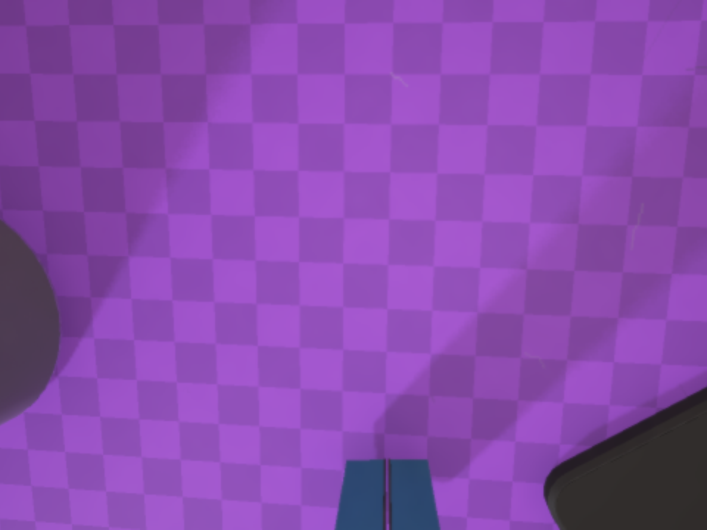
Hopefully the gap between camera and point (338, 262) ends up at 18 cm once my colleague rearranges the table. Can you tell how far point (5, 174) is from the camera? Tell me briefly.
14.6 cm.

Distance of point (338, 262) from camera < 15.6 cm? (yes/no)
yes

